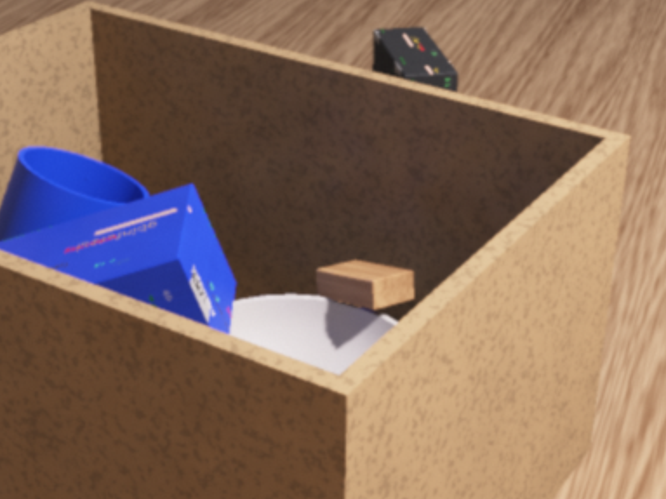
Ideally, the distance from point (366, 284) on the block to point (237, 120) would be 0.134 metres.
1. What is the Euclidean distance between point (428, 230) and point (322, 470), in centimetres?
31.3 cm
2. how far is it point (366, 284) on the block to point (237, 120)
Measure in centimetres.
18.4 cm
